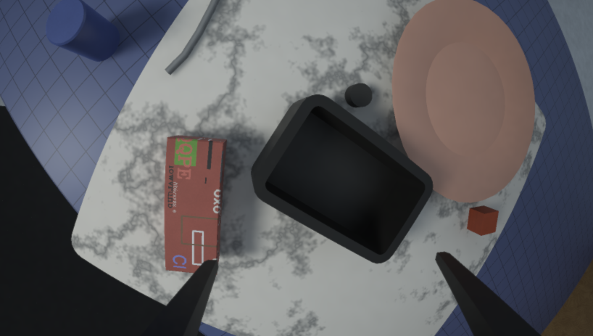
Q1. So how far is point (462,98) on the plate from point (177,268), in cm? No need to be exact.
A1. 27 centimetres.

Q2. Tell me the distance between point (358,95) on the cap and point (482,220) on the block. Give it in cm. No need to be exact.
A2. 17 centimetres.

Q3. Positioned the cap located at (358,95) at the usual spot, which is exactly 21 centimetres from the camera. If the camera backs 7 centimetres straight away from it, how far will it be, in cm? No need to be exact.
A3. 28 centimetres.

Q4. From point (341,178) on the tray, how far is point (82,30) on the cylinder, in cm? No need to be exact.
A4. 21 centimetres.

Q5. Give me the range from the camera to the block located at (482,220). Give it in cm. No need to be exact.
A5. 24 centimetres.

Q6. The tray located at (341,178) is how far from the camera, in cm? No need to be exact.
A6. 23 centimetres.

